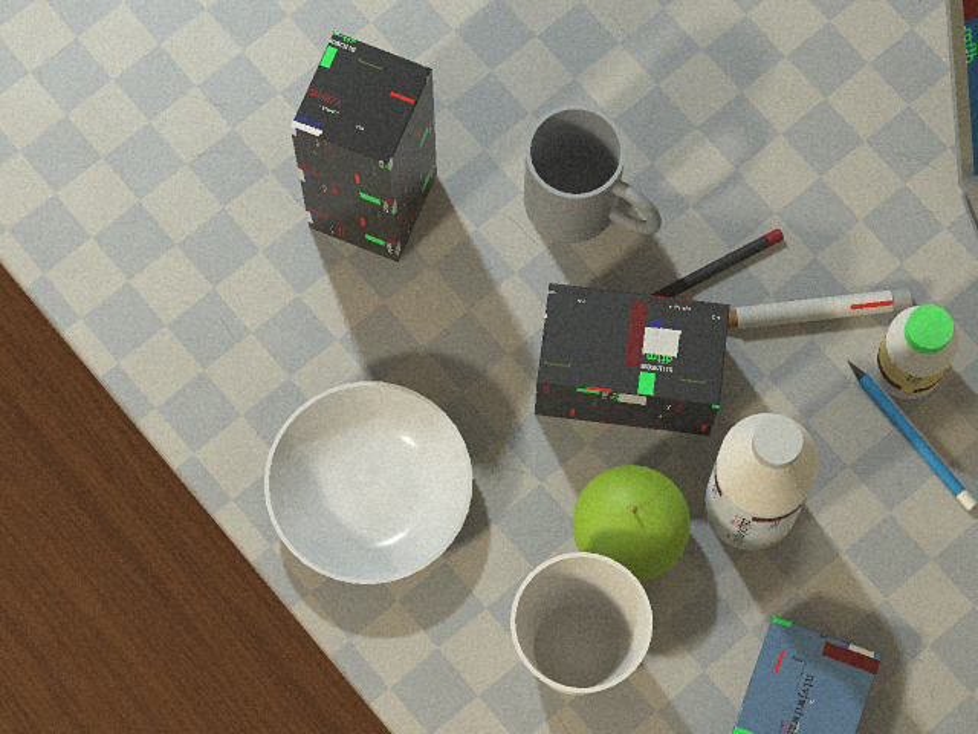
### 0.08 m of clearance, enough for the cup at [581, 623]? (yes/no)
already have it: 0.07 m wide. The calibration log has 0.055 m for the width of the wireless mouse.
yes

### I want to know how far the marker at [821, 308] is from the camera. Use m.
about 1.41 m

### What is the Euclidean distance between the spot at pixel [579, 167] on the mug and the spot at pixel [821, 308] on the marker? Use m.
about 0.15 m

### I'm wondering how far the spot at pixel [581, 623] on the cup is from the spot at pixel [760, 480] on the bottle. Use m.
about 0.14 m

